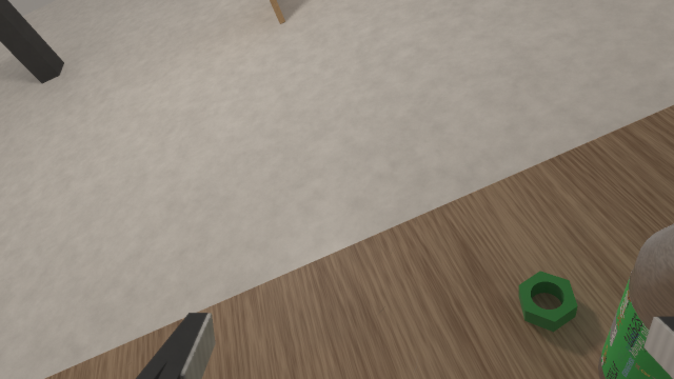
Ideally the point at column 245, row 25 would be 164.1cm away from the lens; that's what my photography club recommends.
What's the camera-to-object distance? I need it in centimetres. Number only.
228.7
